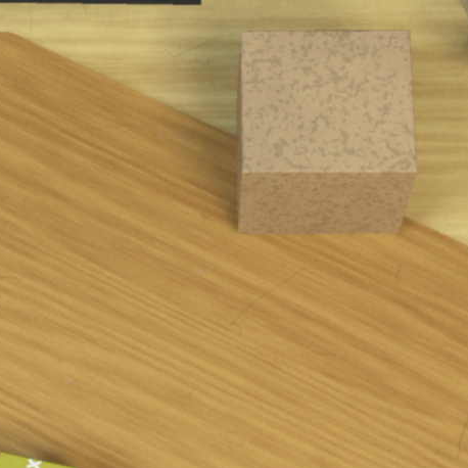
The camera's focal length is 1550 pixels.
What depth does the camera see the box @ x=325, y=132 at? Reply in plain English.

About 73.3 cm.

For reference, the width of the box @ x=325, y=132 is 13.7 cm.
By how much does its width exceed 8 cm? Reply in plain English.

Going by the figure you gave, it's 5.7 cm.

